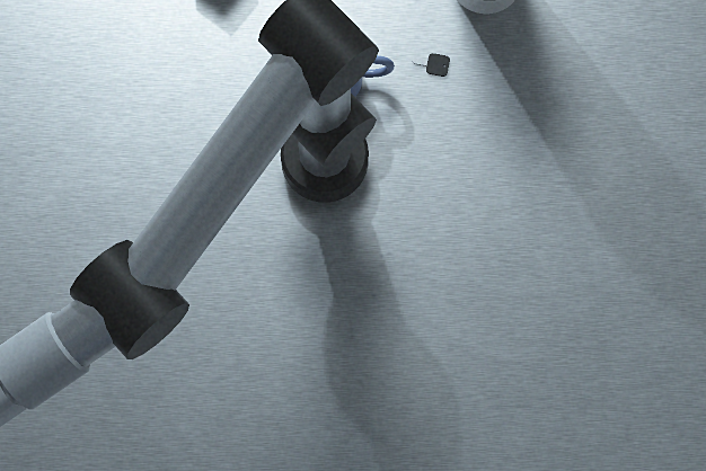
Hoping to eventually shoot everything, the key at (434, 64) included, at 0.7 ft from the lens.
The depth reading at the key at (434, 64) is 6.1 ft.
